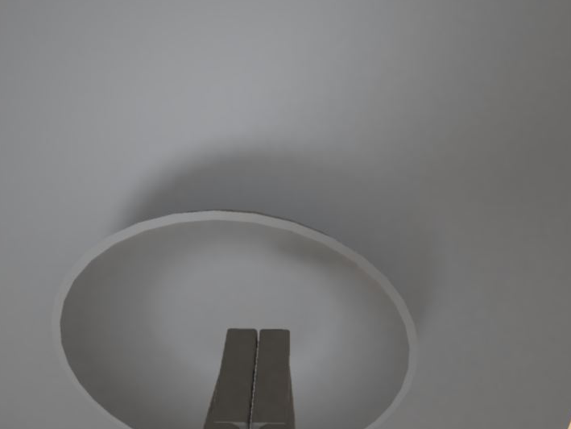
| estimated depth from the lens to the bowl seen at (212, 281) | 16 cm |
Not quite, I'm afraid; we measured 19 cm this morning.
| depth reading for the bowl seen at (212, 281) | 19 cm |
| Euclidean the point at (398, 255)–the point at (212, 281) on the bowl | 9.1 cm |
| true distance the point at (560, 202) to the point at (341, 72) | 11.1 cm |
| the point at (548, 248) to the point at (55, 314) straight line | 22 cm |
